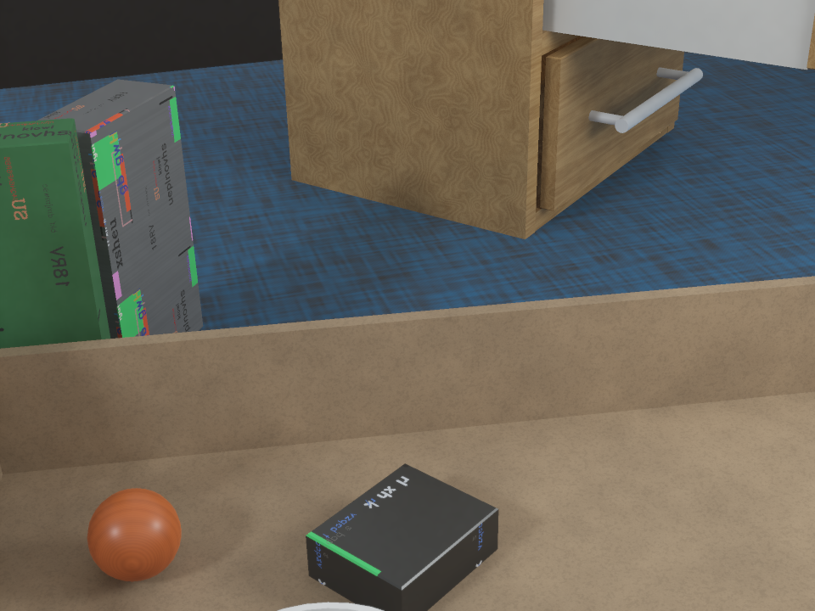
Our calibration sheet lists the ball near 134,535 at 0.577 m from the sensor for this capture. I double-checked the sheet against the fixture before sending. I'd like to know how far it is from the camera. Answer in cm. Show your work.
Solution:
Depth = 57.7 cm (from the question)
No estimate is needed, so the answer is 57.7 cm.
